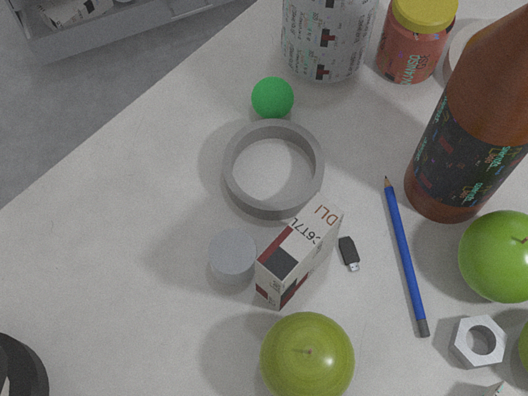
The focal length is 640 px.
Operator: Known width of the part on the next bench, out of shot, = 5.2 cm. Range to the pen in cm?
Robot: 55.3 centimeters
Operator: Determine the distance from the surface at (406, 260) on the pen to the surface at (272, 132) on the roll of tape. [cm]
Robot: 16.9 centimeters
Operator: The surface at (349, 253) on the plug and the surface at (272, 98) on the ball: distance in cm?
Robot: 15.5 centimeters
